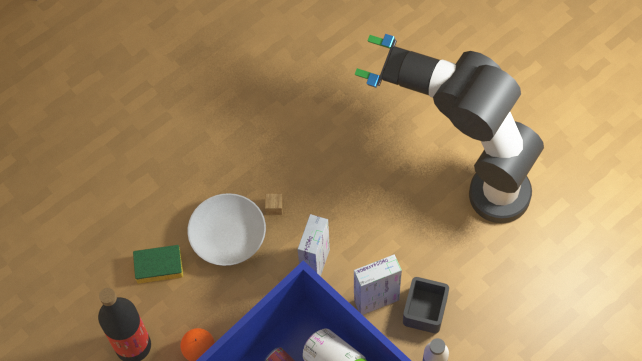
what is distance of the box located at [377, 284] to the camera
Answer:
about 2.51 m
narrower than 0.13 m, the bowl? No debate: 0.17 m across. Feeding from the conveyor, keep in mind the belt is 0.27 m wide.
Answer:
no
